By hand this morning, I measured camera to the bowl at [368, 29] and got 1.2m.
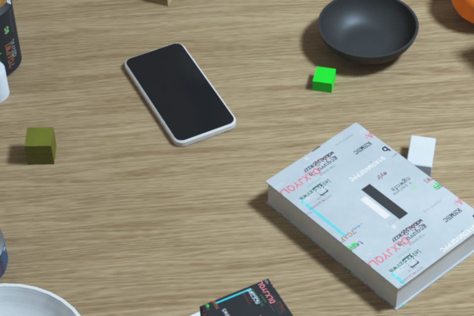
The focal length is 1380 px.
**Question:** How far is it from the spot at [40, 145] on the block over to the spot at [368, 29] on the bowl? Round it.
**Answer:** 0.3m

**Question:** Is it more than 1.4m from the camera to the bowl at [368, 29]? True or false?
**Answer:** false

